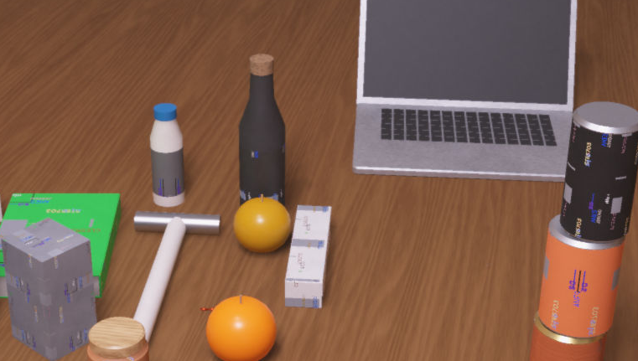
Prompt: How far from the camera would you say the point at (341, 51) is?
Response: Roughly 218.3 centimeters.

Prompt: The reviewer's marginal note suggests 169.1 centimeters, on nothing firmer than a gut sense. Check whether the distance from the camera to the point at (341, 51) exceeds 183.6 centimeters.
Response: yes

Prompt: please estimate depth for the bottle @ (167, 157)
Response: I'd estimate 163.3 centimeters.

